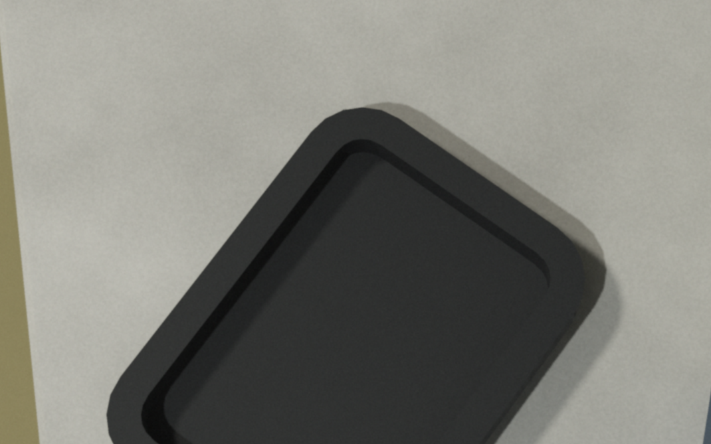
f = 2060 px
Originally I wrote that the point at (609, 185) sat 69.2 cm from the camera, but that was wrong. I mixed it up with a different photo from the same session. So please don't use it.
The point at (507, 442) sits 45.5 cm from the camera.
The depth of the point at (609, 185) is 47 cm.
